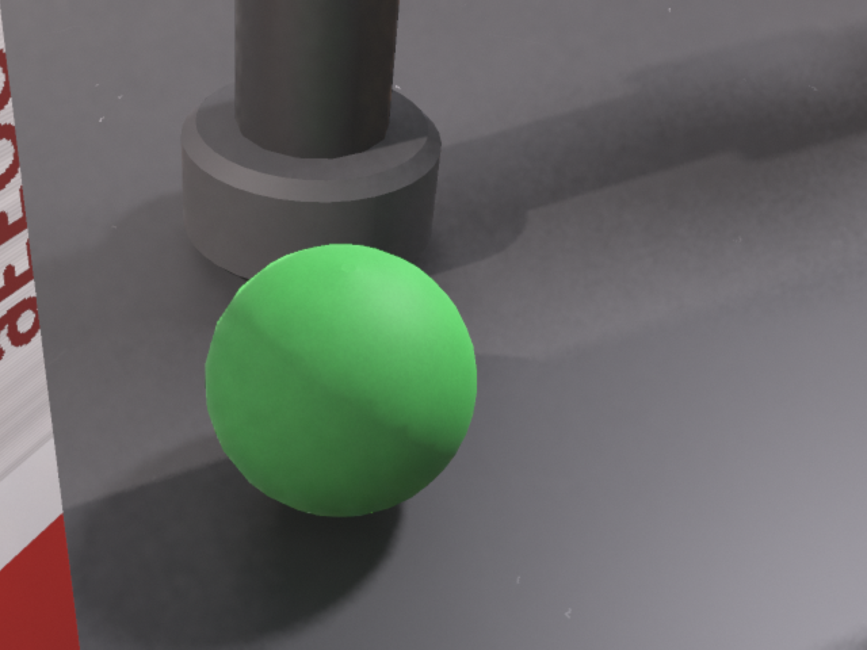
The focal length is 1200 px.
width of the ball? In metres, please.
0.054 m.
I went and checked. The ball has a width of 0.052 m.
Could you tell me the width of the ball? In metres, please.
0.052 m.
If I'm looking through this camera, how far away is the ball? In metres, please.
0.215 m.
